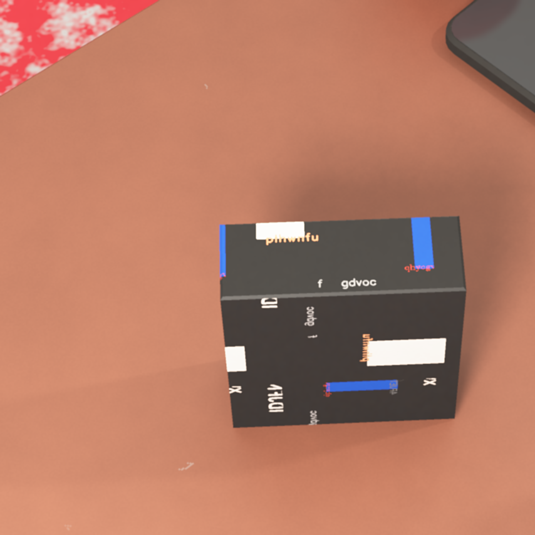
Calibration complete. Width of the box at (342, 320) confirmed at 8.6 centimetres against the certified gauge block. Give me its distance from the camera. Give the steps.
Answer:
Actual span = 8.6 cm (your figure)
Edge pixels: (223, 326), (464, 317)
Apparent span = √((464 − 223)² + (326 − 317)²) = 241 px
Focal length ≈ 1920 px
Distance = focal length × actual span ÷ apparent span = 1920 × 8.6 ÷ 241 = 68.5 cm
